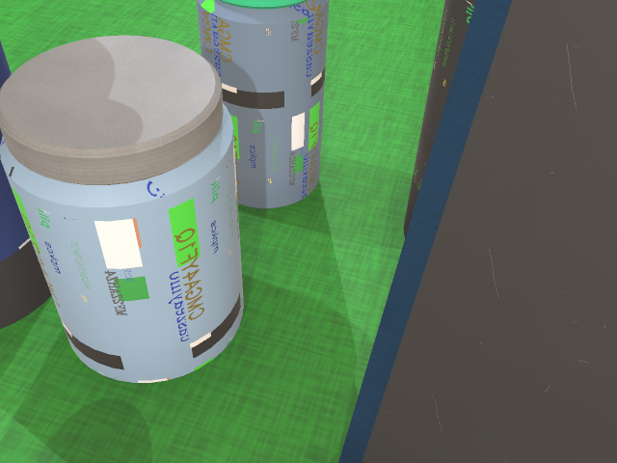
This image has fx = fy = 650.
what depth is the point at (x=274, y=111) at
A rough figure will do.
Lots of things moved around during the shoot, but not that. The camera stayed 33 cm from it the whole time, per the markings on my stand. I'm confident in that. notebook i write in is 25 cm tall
33 cm

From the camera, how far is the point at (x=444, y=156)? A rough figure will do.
Around 19 cm

